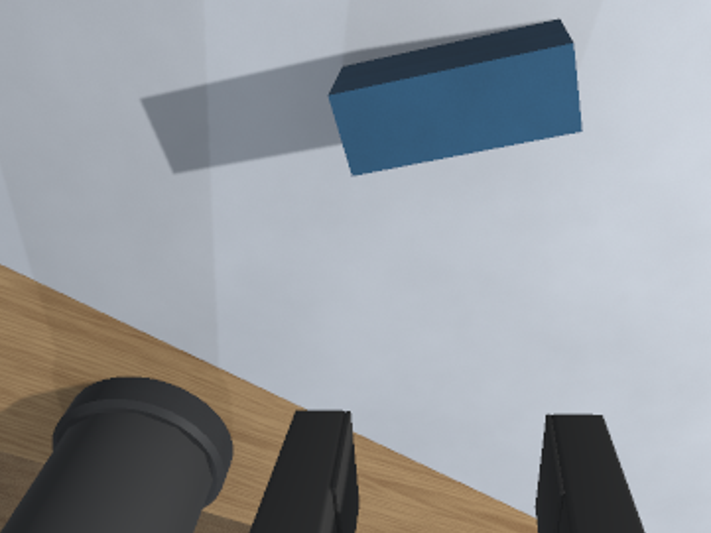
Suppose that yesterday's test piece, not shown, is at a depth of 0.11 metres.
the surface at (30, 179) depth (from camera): 0.31 metres
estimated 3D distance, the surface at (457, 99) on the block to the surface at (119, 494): 0.22 metres
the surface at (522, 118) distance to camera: 0.23 metres
